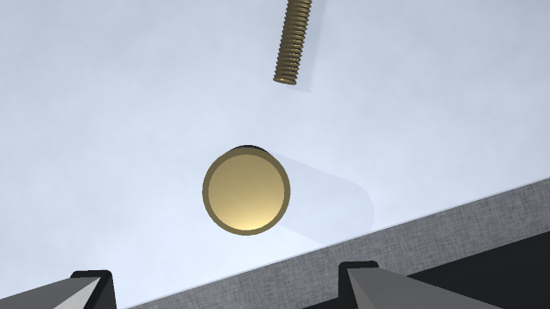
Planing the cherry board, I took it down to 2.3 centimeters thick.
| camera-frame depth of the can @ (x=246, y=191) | 31.3 centimeters |
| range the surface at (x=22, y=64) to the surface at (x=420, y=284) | 41.4 centimeters |
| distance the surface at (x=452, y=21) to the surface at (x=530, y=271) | 80 centimeters |
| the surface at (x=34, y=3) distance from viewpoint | 43.4 centimeters |
